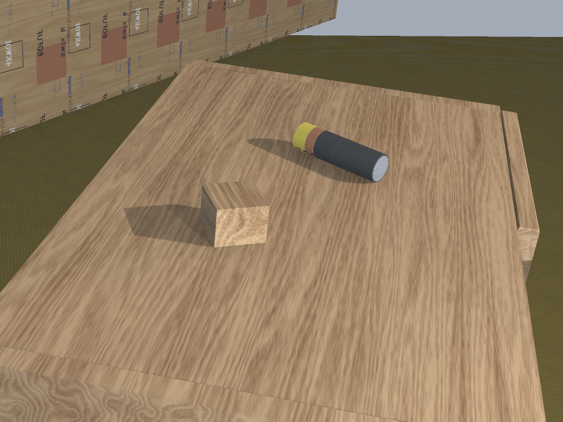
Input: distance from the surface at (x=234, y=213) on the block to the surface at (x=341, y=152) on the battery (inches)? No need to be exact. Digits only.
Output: 5
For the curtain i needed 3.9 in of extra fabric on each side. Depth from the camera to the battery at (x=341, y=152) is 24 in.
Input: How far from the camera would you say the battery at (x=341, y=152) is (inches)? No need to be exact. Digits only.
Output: 24
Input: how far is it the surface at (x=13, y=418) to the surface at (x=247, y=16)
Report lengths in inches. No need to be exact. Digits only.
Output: 179
